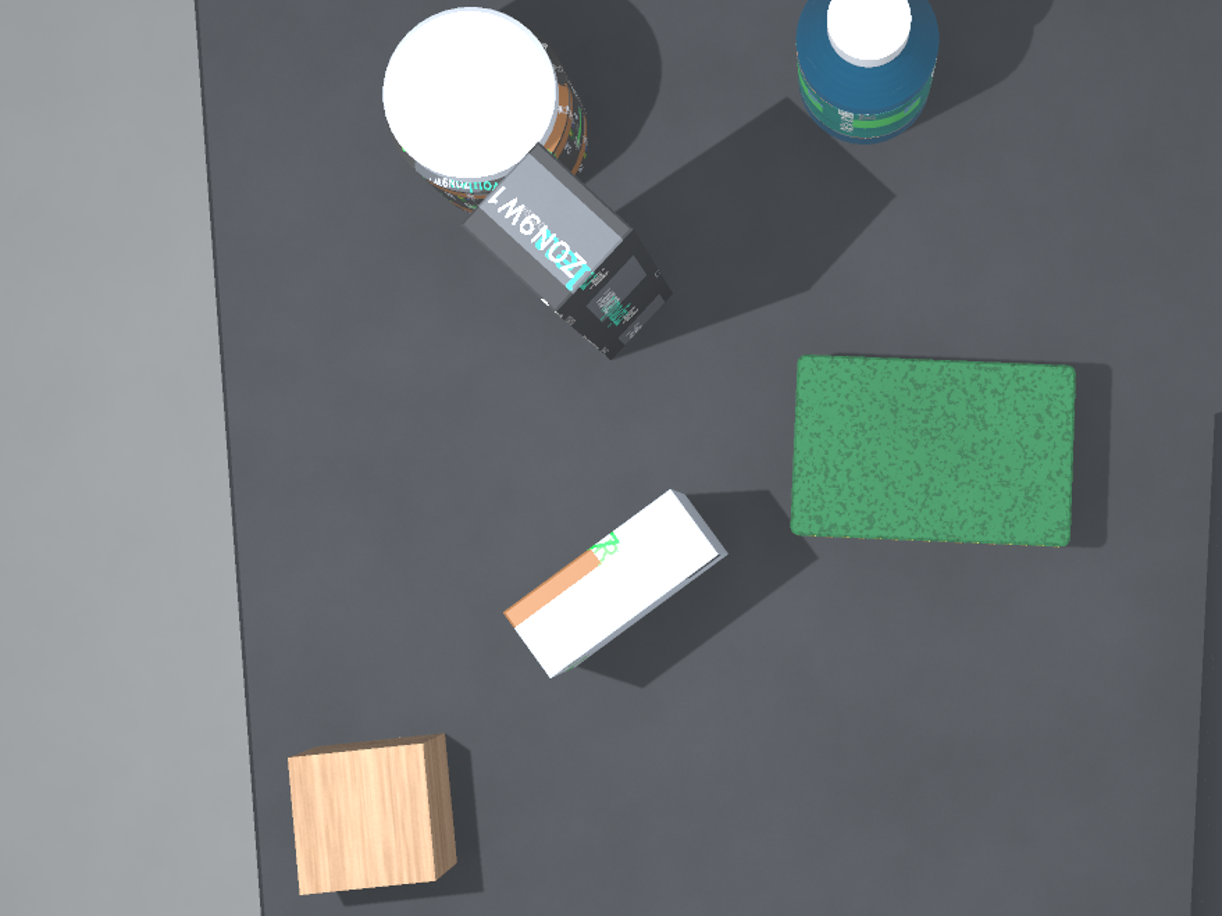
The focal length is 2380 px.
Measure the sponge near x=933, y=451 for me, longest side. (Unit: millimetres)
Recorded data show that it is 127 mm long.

127 millimetres

